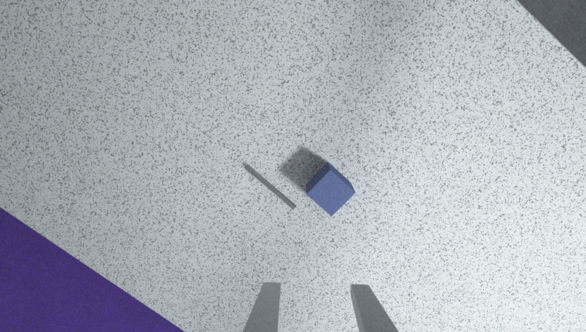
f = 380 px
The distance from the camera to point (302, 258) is 0.5 metres.
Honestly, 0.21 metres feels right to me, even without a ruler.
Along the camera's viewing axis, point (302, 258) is 0.5 metres out.
